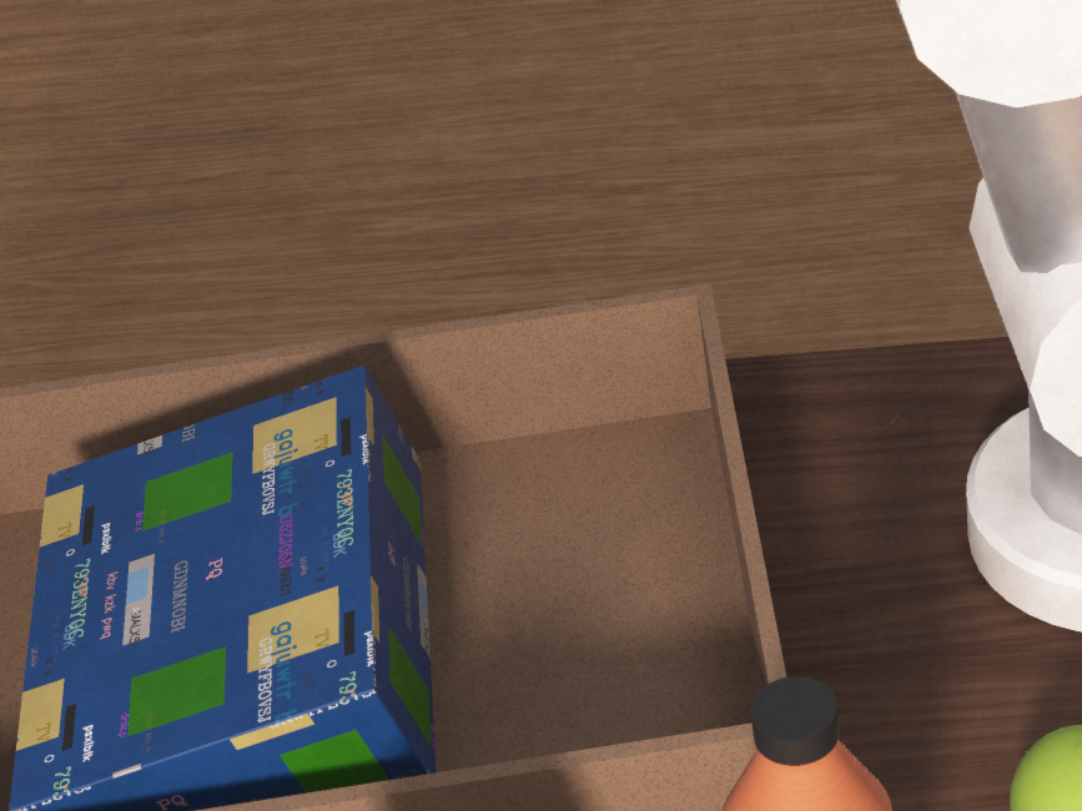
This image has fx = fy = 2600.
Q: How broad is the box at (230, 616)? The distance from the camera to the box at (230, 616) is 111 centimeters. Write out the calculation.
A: Distance = 111.0 cm (your figure)
Endpoints: (31, 627), (425, 564)
Size in pixels = sqrt((425 - 31)^2 + (627 - 564)^2) = 399 px
Physical size = distance * size in pixels / focal length = 111.0 * 399 / 2600 = 17.0 cm
